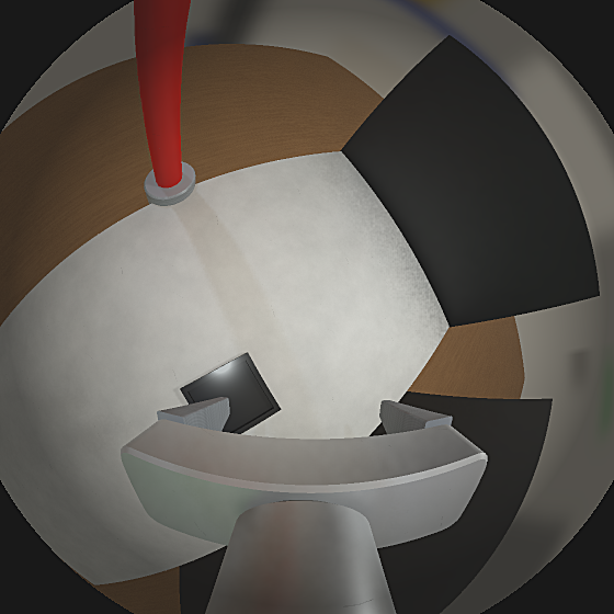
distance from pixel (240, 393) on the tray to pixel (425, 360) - 39.3 cm
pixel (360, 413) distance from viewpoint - 34.3 cm
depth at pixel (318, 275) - 35.8 cm
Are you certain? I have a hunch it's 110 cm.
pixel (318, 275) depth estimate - 35.8 cm
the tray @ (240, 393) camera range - 27.2 cm
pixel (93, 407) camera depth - 17.8 cm
